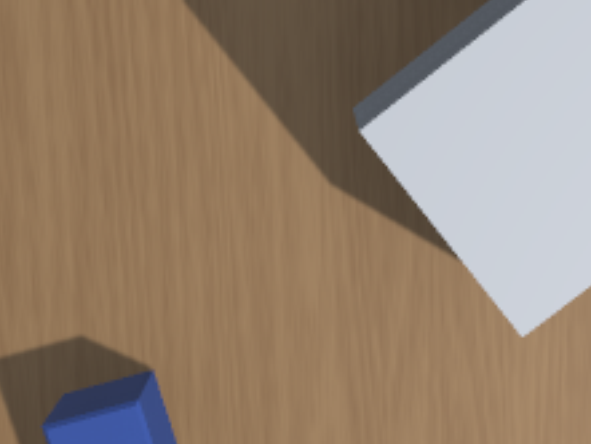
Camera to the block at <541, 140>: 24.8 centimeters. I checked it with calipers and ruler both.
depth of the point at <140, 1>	30.8 centimeters.
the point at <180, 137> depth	31.5 centimeters.
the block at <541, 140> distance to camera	24.8 centimeters.
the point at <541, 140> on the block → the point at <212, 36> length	10.7 centimeters.
